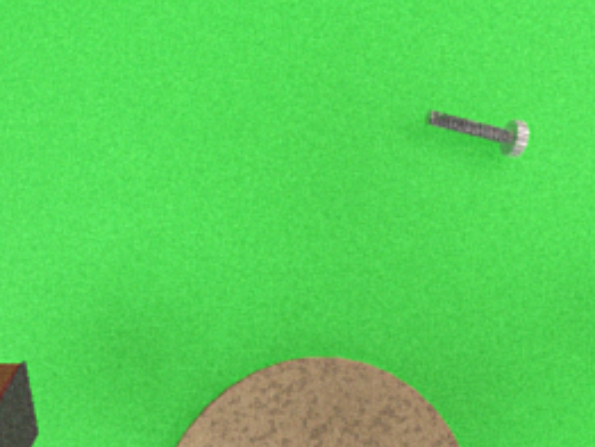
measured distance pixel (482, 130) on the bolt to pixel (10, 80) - 0.138 meters.
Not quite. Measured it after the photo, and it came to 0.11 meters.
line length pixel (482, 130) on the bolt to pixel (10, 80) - 0.11 meters.
